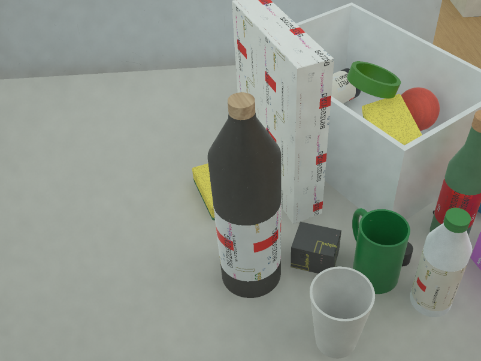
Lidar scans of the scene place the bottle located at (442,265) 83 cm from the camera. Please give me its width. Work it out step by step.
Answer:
Distance from the camera ≈ 83.0 cm (given)
Edges: (421, 254), (465, 269)
Size in the image = √((465 − 421)² + (269 − 254)²) = 46 px
Focal length ≈ 540 px
True size = distance from the camera × size in the image ÷ focal length = 83.0 × 46 ÷ 540 = 7.1 cm
